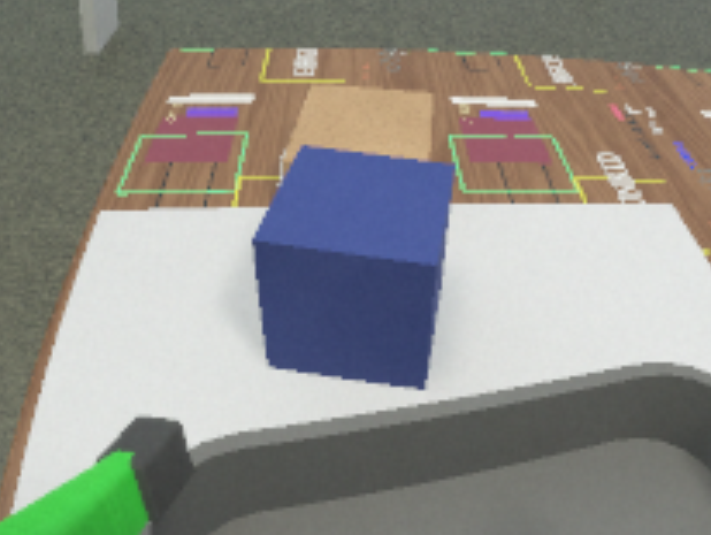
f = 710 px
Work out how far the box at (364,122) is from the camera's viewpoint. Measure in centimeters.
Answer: 31 centimeters
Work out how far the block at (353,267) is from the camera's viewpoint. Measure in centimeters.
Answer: 20 centimeters
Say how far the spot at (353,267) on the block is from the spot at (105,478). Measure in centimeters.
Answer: 11 centimeters
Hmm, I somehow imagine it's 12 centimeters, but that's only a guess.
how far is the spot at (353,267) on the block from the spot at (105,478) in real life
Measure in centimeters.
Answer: 11 centimeters
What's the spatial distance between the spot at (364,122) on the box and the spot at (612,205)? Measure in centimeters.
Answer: 12 centimeters
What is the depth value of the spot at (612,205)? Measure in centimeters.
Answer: 31 centimeters
